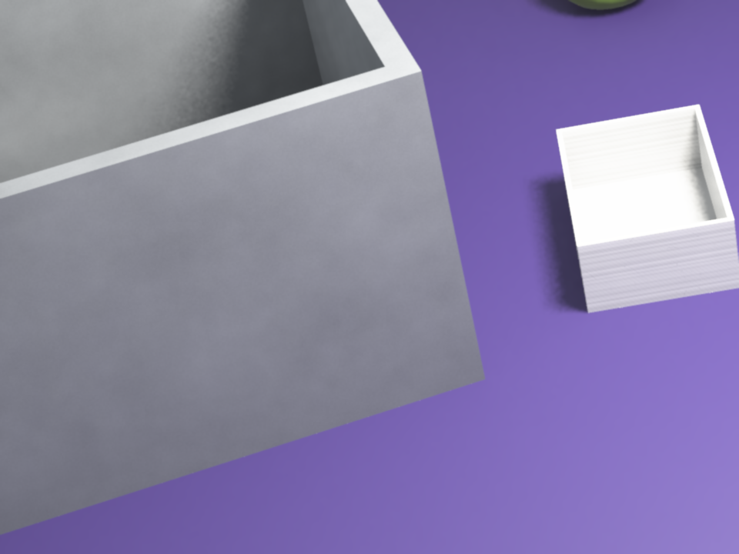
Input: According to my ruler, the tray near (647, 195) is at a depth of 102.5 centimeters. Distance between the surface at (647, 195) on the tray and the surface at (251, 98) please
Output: Approximately 23.3 centimeters.
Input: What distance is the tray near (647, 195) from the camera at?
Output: 102.5 centimeters.
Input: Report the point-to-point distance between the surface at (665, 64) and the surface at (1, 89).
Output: Approximately 38.1 centimeters.
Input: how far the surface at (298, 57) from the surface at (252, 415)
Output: Approximately 26.6 centimeters.
